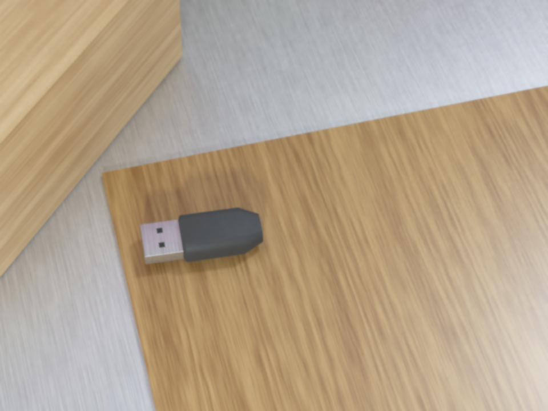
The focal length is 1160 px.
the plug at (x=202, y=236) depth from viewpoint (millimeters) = 352
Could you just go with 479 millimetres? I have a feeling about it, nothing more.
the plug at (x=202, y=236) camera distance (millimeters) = 352
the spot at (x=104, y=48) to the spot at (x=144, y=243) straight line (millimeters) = 60
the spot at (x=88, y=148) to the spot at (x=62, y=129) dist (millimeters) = 23
